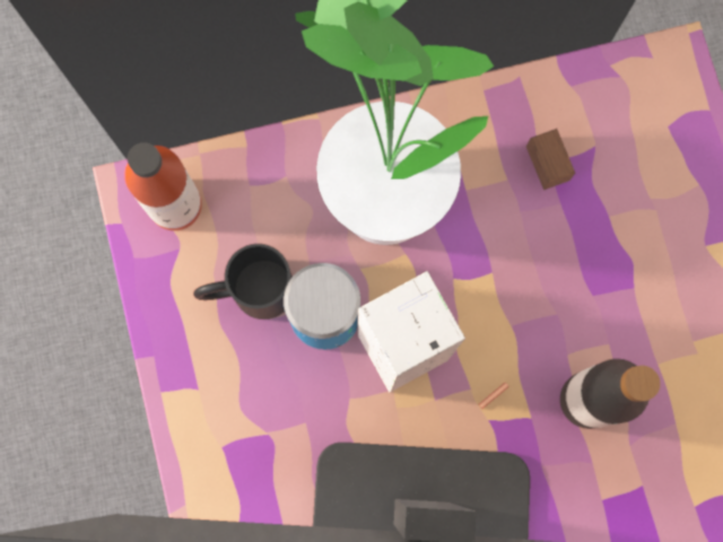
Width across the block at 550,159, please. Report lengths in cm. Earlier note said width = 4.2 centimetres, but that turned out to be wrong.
3.5 centimetres
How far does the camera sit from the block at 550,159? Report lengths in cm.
119.9 centimetres
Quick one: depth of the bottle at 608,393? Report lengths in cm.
101.9 centimetres
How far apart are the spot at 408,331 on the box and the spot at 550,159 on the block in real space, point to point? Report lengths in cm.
30.9 centimetres
